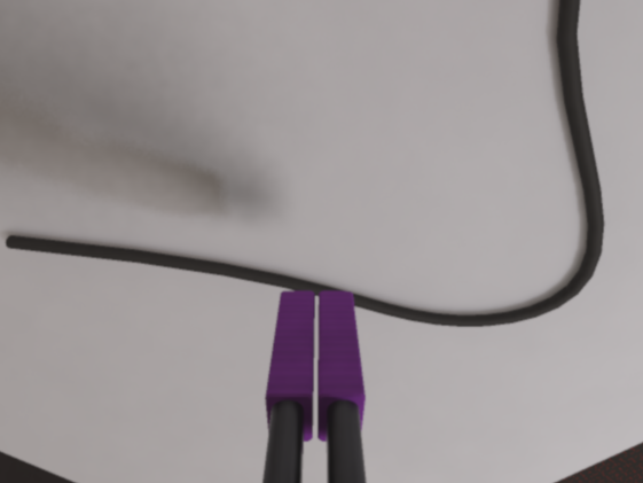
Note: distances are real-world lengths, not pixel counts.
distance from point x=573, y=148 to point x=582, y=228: 3.9 cm
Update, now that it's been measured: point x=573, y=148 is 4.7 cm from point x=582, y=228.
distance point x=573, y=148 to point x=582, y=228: 4.7 cm
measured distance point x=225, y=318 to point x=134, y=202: 8.5 cm
